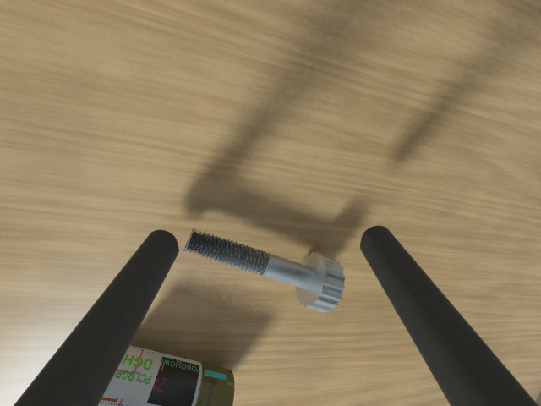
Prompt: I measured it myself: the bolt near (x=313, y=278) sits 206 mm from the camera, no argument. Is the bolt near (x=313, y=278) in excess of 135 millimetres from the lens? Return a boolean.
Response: True

